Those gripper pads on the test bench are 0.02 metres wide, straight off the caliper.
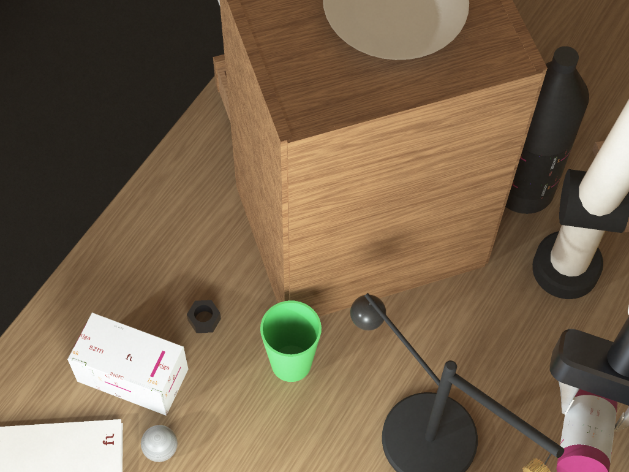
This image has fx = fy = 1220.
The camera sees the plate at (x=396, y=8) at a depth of 1.32 metres.
